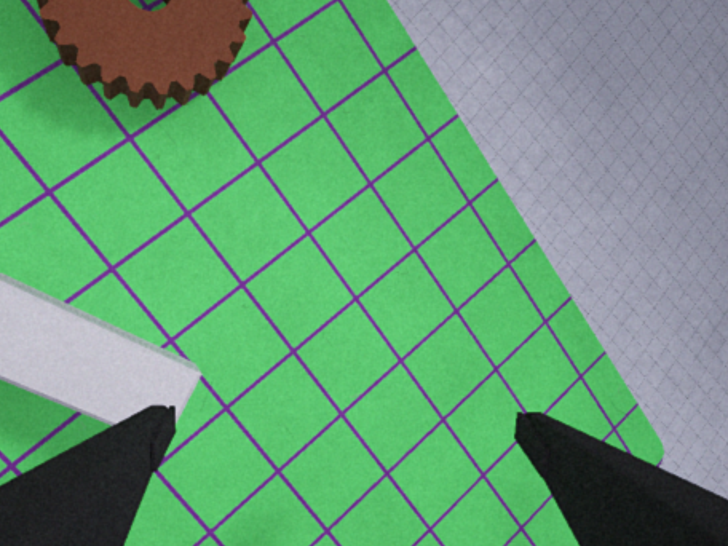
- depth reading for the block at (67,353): 15.1 cm.
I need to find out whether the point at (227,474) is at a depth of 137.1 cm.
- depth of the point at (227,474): 19 cm.
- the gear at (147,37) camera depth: 16.1 cm.
